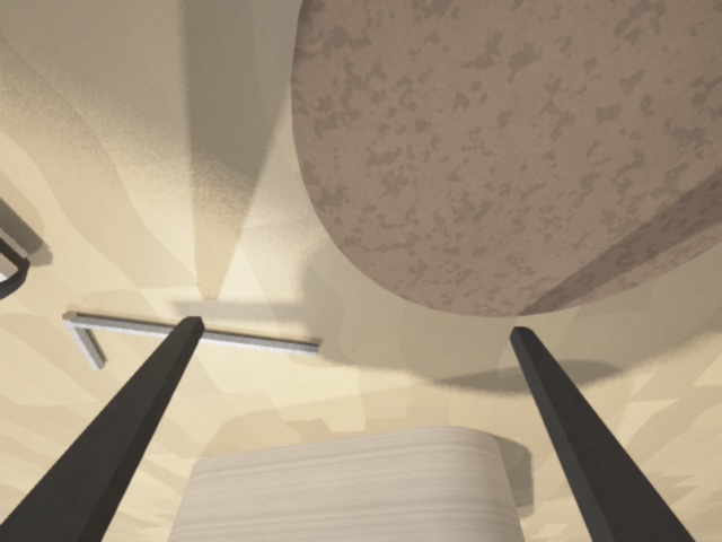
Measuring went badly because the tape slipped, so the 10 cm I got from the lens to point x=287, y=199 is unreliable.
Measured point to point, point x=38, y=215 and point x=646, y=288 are 16 cm apart.
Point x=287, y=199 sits 8 cm from the camera.
